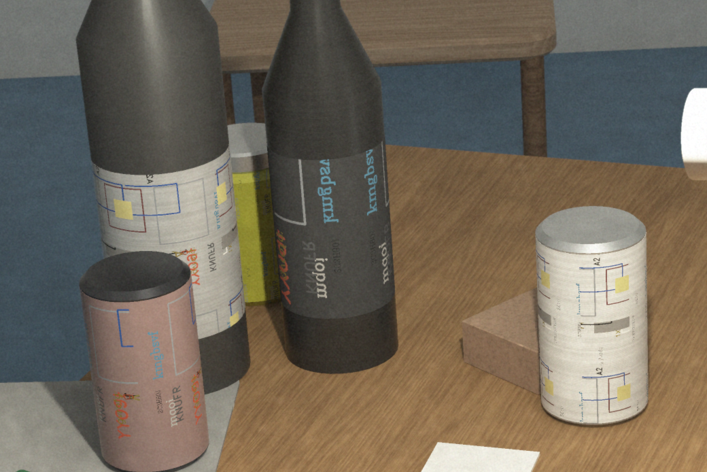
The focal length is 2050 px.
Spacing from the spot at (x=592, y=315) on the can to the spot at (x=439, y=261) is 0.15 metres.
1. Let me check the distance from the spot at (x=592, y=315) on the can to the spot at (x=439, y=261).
The answer is 0.15 metres.
